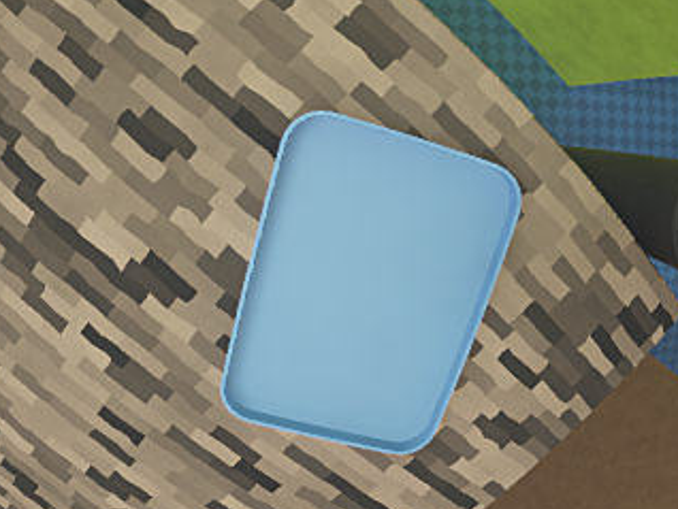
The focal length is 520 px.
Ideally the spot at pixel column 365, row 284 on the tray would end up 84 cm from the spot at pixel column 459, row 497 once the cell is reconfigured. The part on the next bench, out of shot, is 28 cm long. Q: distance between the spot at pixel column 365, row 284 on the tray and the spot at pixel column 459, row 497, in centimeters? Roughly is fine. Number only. 21
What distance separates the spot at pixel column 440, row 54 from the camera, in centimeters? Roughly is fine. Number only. 31
